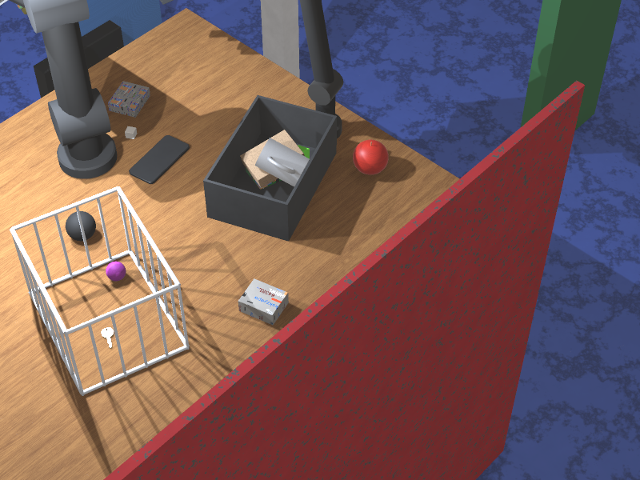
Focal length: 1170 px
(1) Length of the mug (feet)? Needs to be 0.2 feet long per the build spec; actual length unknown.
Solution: 0.3
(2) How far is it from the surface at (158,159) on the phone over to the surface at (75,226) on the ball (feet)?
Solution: 1
